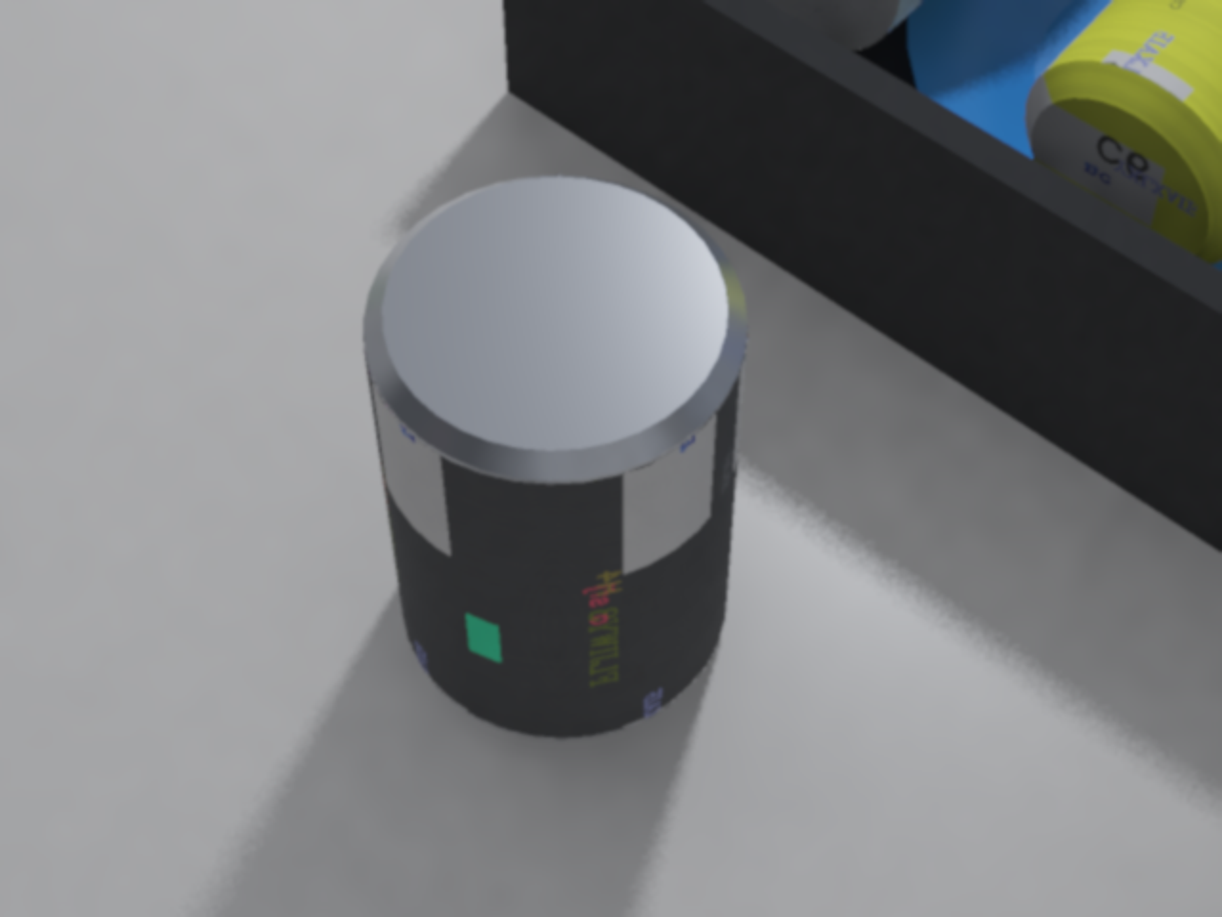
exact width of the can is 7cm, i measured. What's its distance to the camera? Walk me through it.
True span = 7.0 cm (your figure)
Edges: (380, 457), (737, 457)
Apparent span = 737 − 380 = 357 px
Focal length ≈ 2350 px
Depth = focal length × true span / apparent span = 2350 × 7.0 / 357 = 46.1 cm
